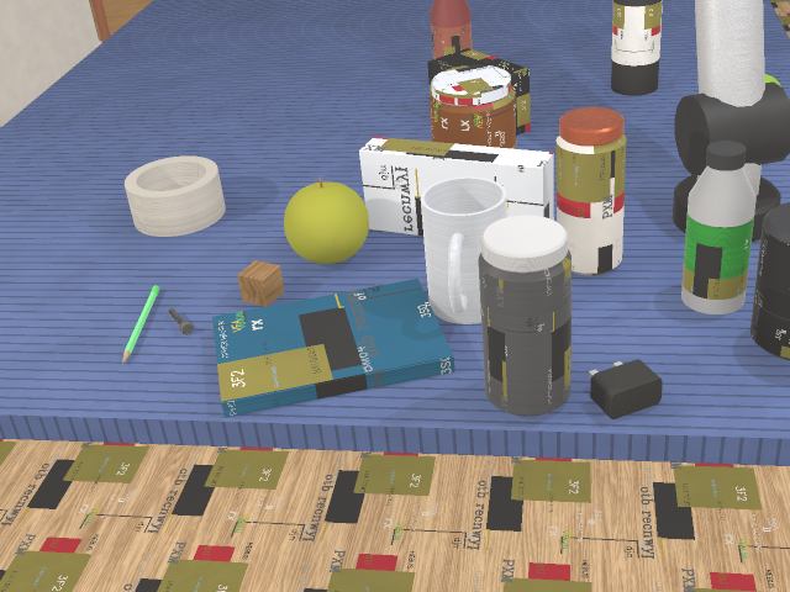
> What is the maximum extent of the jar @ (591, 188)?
about 15.2 cm
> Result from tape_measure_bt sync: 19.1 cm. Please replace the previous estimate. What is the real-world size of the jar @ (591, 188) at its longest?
19.1 cm
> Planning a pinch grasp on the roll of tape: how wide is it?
about 12.3 cm
